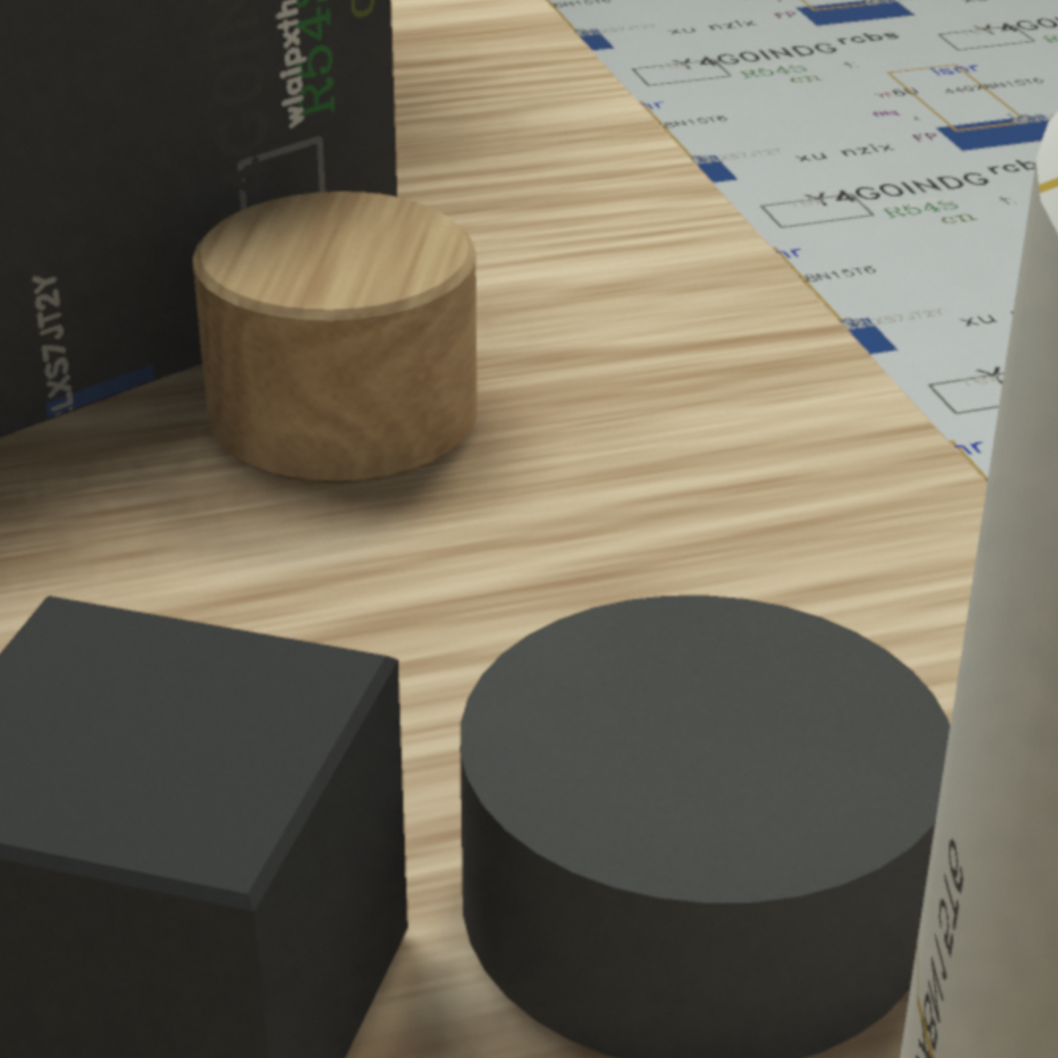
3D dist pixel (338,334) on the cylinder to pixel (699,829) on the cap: 10 cm
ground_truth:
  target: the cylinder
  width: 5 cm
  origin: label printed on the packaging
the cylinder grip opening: 5 cm
